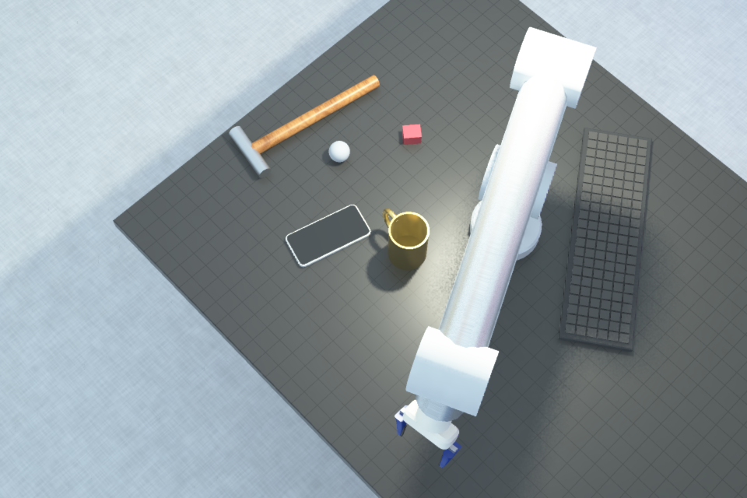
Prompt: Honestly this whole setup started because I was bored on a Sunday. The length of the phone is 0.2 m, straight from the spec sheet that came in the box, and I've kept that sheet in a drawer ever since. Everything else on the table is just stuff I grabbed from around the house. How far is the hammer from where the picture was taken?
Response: 2.91 m

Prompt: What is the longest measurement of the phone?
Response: 0.2 m

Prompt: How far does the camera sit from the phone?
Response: 2.8 m

